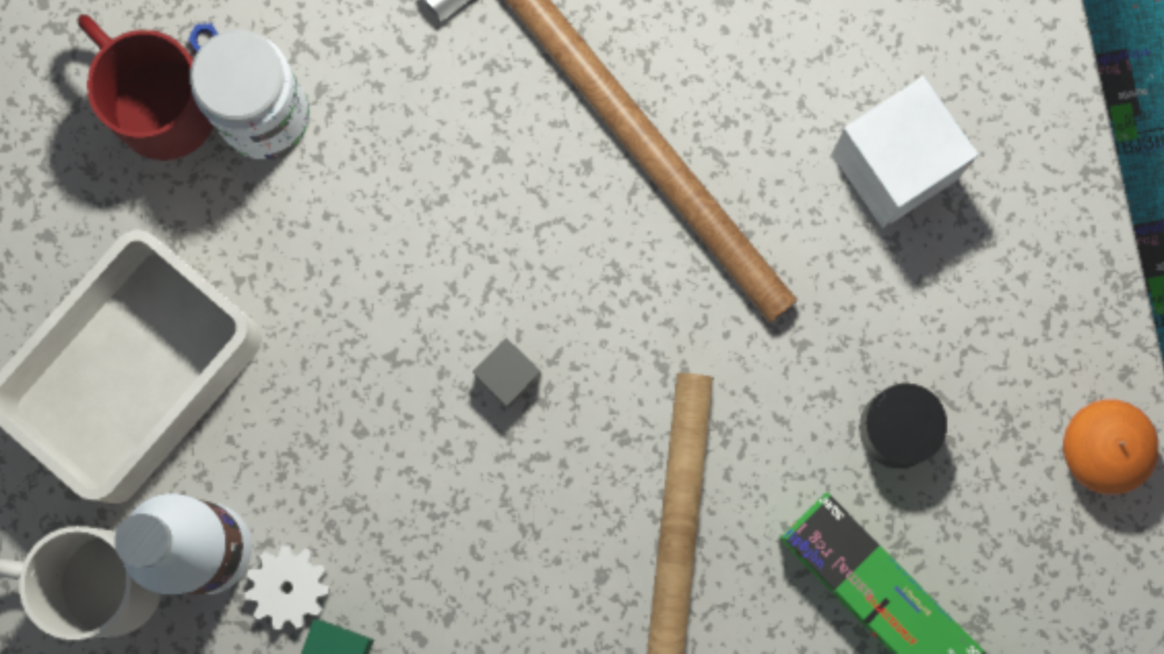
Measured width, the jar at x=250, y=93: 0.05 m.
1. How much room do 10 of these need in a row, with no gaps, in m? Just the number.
0.5
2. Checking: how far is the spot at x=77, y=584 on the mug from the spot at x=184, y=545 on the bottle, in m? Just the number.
0.17
